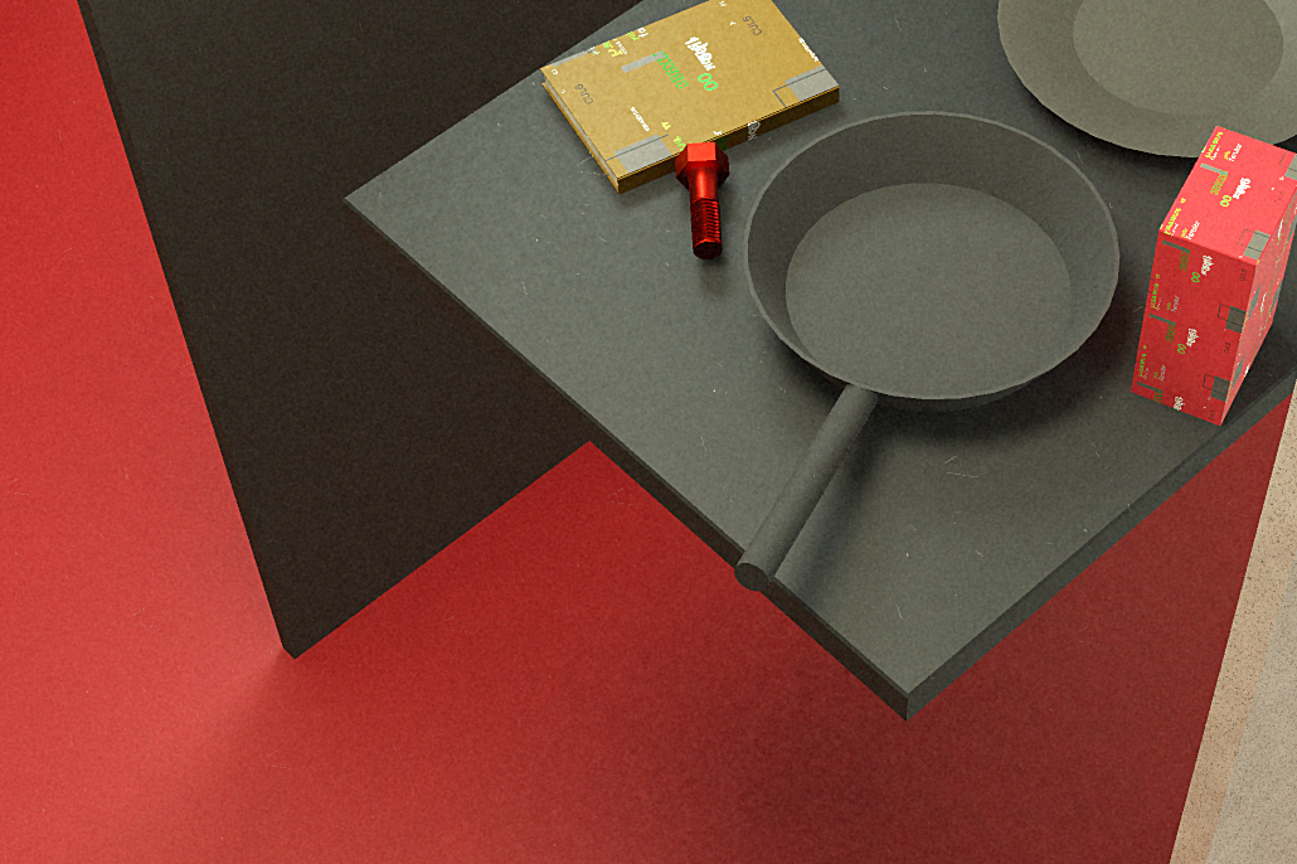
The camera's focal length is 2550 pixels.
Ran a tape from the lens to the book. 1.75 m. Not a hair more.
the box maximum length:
0.18 m
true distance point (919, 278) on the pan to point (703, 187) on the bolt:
0.16 m
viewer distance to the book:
1.75 m
